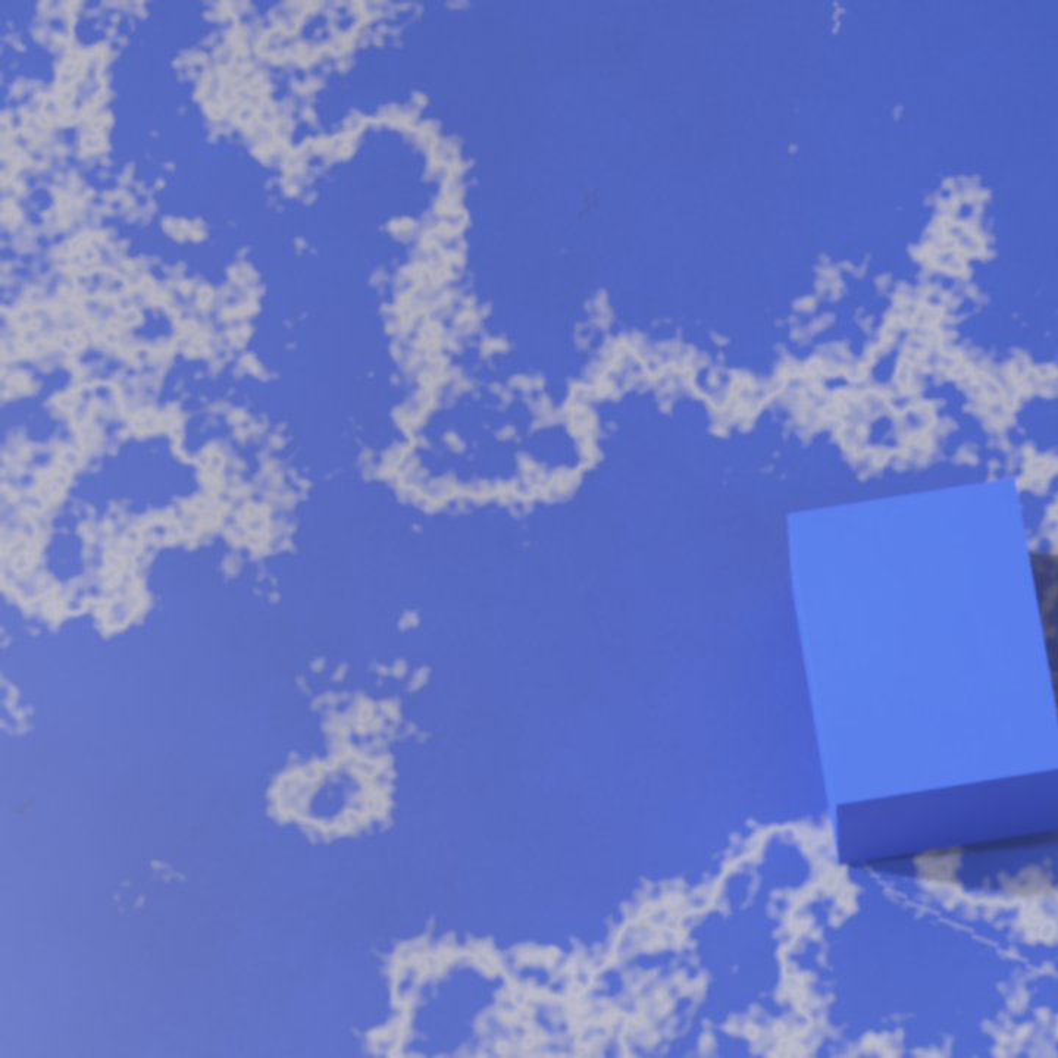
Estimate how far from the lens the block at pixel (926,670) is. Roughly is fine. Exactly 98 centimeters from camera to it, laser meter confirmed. 98 centimeters
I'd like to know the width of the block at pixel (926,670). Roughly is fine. ~4 centimeters
